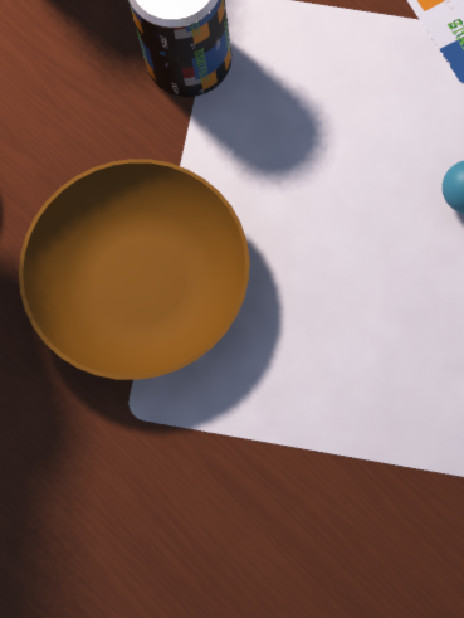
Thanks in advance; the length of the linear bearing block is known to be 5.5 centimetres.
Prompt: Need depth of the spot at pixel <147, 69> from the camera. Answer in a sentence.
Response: Relative to the camera, the spot at pixel <147, 69> sits at a depth of 99.9 centimetres.

